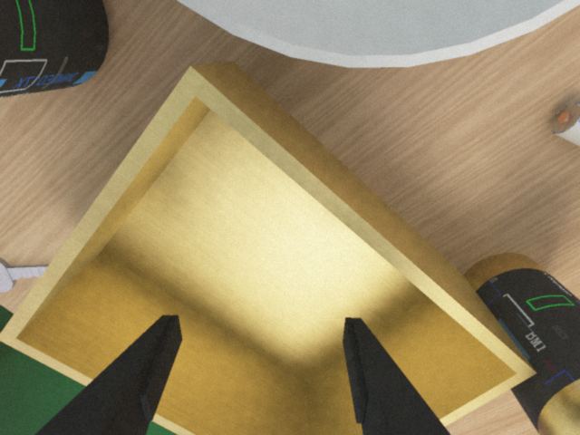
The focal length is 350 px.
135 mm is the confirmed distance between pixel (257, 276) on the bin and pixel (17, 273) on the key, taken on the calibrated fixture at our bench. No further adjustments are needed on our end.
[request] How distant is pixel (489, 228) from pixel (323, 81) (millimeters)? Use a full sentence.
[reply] Measured in 3D, the distance from pixel (323, 81) to pixel (489, 228) is 115 mm.
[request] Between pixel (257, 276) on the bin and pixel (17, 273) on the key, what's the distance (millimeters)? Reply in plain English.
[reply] Straight-line distance, pixel (257, 276) on the bin to pixel (17, 273) on the key: 135 mm.
